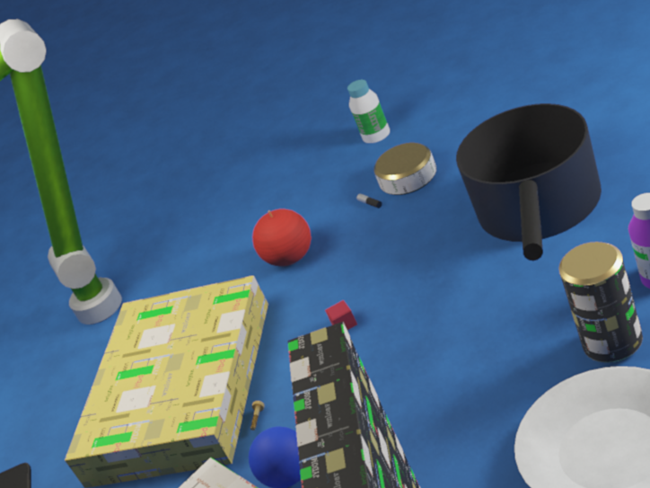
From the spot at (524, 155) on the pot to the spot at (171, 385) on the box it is 22 in.
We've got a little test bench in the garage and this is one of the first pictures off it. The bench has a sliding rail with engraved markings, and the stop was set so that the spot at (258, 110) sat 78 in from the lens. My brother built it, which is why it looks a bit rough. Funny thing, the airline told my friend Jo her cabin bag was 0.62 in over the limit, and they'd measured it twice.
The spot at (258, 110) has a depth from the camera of 78 in.
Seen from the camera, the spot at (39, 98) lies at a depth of 59 in.
